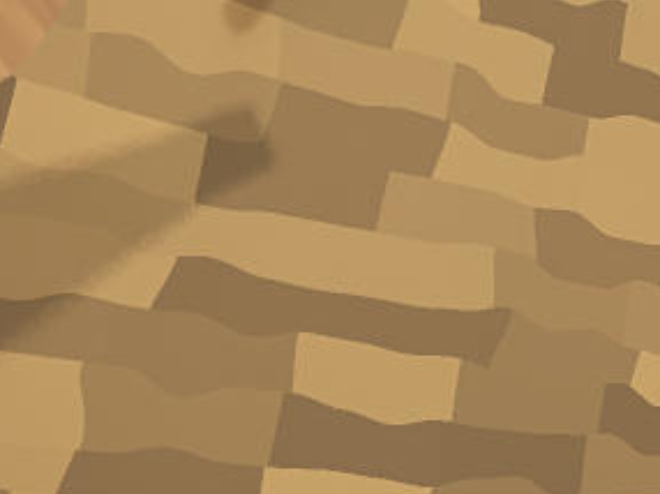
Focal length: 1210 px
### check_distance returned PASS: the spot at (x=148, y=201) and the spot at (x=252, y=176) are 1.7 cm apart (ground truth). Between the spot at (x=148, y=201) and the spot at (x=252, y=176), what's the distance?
Taking depth into account, the spot at (x=148, y=201) and the spot at (x=252, y=176) are 1.7 cm apart.

